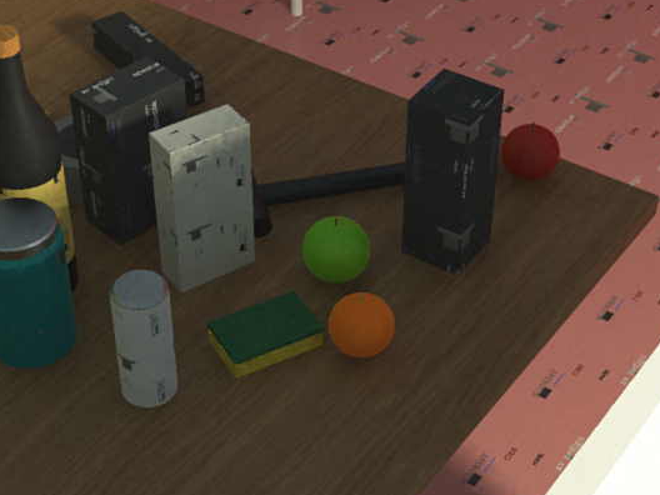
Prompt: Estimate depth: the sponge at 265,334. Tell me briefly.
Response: The sponge at 265,334 has a depth from the camera of 4.7ft.

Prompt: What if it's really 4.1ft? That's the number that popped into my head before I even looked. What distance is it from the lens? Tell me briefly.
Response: The camera is separated from the sponge at 265,334 by 4.7ft.

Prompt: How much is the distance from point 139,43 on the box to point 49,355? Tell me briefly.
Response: Between point 139,43 on the box and point 49,355, the distance is 1.7ft.

